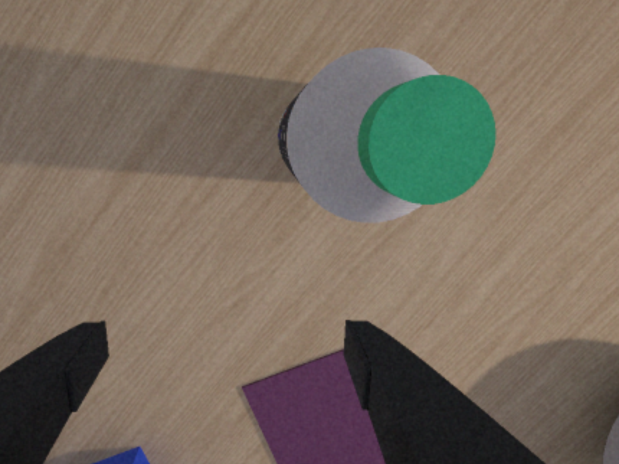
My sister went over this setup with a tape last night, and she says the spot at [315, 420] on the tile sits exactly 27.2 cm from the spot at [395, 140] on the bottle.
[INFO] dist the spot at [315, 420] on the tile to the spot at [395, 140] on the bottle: 27.2 cm
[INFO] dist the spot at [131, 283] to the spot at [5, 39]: 16.8 cm
